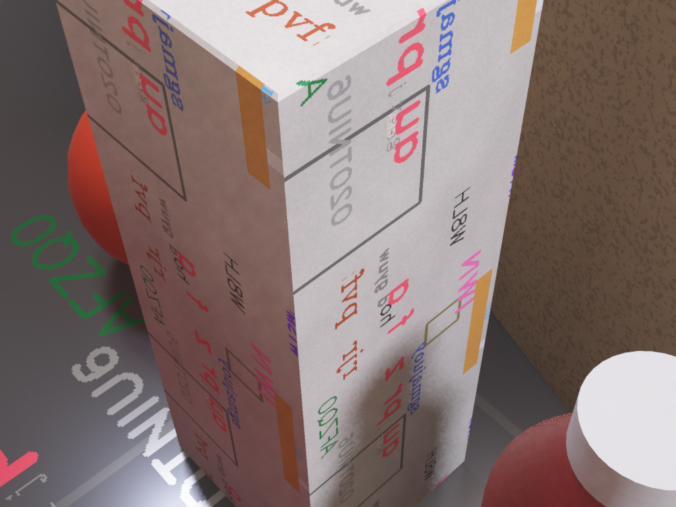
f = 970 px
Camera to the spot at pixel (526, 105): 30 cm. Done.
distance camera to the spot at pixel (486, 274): 25.5 cm
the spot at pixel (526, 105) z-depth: 30 cm
